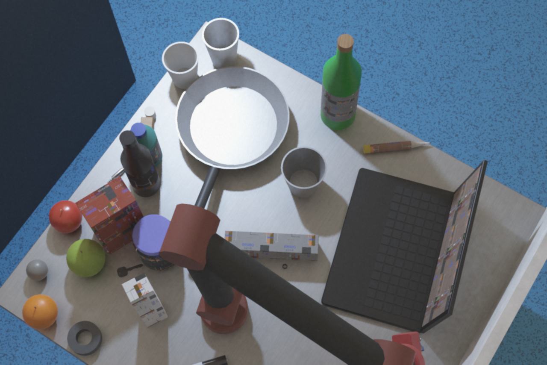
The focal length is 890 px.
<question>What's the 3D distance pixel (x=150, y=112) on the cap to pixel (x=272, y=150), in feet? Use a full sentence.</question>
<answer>Taking depth into account, pixel (x=150, y=112) on the cap and pixel (x=272, y=150) are 0.9 feet apart.</answer>
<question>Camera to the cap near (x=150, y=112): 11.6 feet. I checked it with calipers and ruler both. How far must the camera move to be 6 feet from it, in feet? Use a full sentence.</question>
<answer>Going by the figure you gave, it's 5.6 feet.</answer>
